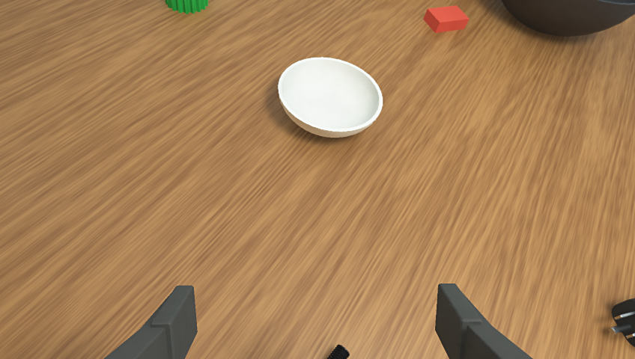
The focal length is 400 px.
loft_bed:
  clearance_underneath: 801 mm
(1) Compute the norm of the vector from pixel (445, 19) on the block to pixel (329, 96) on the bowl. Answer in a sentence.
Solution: A straight line from pixel (445, 19) on the block to pixel (329, 96) on the bowl would be 205 mm long.
